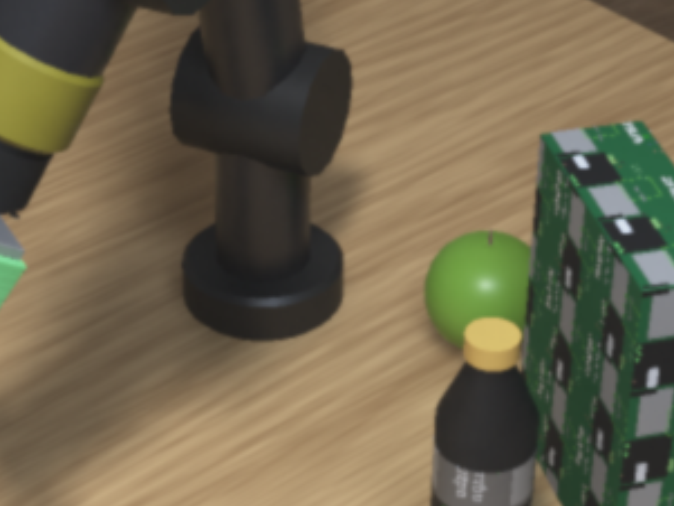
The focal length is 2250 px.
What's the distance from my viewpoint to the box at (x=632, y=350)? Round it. 120 cm
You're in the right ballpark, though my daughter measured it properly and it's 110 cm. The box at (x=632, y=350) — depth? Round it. 110 cm
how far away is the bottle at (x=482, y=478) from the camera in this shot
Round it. 112 cm
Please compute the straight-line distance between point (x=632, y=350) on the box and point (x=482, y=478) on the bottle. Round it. 10 cm
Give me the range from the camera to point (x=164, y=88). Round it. 161 cm
